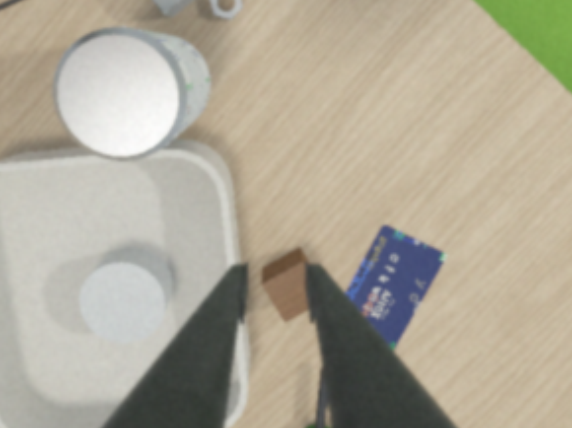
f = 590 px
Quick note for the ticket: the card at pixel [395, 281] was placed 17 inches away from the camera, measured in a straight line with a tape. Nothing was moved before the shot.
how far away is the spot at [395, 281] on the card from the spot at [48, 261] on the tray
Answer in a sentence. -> It comes to 9.8 inches.
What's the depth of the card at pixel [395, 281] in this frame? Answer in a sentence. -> That's given as 17 inches.
